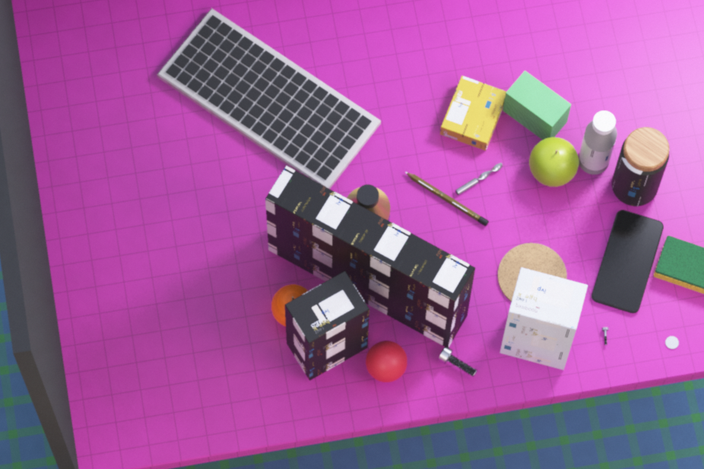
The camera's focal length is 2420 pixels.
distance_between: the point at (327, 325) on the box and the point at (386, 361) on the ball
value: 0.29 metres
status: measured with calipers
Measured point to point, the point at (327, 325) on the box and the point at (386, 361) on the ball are 0.29 metres apart.
